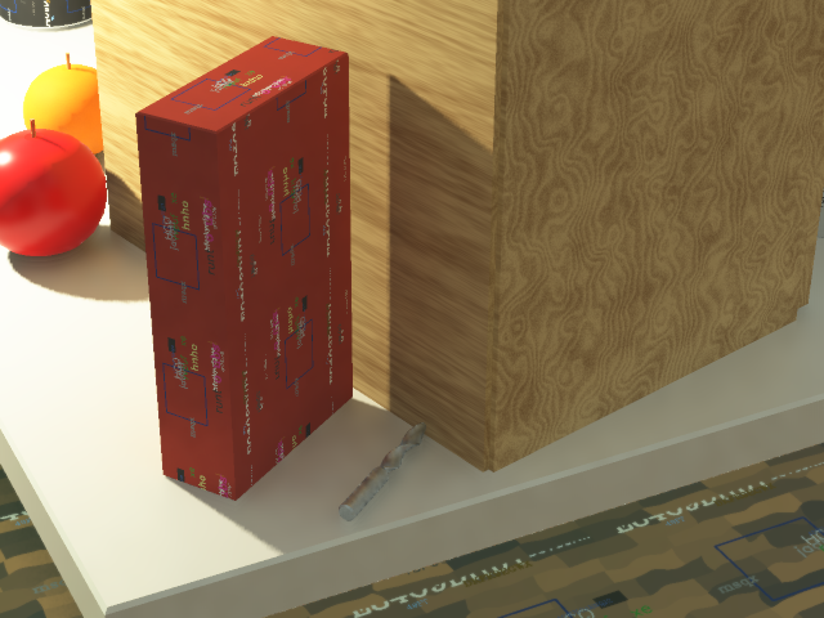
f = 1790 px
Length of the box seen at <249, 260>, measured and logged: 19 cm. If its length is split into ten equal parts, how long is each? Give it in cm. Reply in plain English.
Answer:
That would be 1.9 cm.
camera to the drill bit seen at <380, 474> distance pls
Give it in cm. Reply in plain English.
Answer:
The camera is separated from the drill bit seen at <380, 474> by 78.9 cm.
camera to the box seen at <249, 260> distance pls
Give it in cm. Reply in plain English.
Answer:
The box seen at <249, 260> has a depth from the camera of 74.2 cm.
